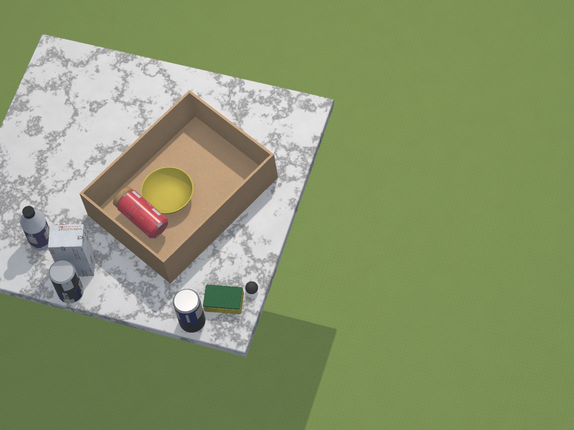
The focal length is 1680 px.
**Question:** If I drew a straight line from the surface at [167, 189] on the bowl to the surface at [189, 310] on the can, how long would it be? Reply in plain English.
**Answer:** I get 0.42 metres.

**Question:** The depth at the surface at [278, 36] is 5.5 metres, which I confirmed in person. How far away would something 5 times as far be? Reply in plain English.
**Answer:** That comes to 27.5 metres.

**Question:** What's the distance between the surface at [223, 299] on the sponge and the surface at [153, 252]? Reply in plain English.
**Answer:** I get 0.2 metres.

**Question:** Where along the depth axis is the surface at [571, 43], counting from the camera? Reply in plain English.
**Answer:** The depth is 5.4 metres.

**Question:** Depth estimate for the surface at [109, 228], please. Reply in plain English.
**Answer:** 4.22 metres from the camera.

